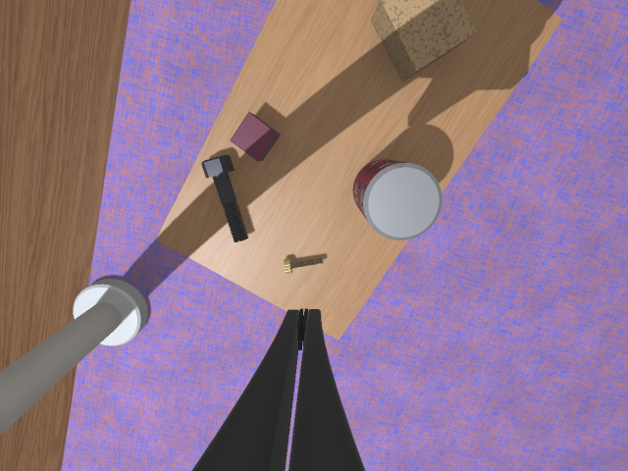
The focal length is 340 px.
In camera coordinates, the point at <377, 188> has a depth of 315 millimetres.
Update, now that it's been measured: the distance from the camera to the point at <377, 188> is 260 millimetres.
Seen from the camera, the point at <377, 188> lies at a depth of 260 millimetres.
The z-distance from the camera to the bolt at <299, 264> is 361 millimetres.
